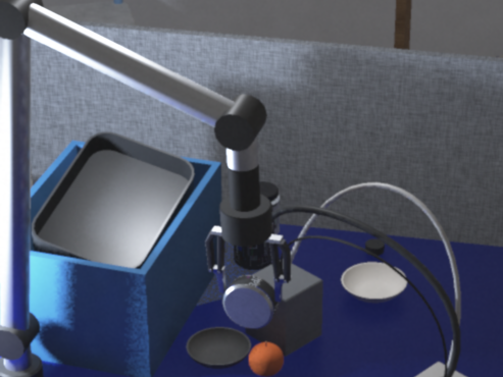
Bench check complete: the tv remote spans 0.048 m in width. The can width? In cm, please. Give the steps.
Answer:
Depth ≈ 249.6 cm
Opposite edges: (227, 288), (274, 314)
Size in the image = √((274 - 227)² + (314 - 288)²) = 54 px
Focal length ≈ 1570 px
Physical size = depth × size in the image / focal length = 249.6 × 54 / 1570 = 8.6 cm
